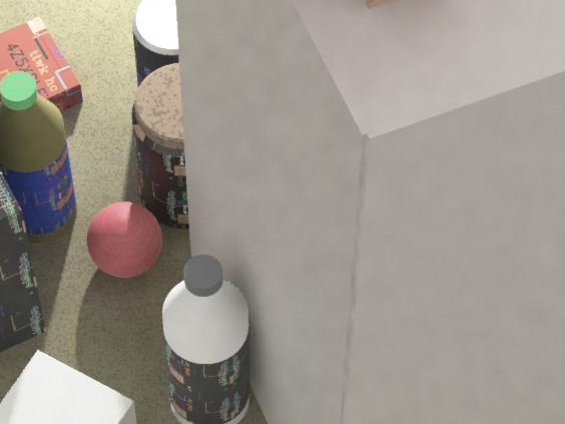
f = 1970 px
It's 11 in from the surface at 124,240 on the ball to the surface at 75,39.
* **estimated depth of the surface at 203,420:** 66 in
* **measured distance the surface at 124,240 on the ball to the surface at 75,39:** 11 in
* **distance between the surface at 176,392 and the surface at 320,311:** 13 in
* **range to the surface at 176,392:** 65 in
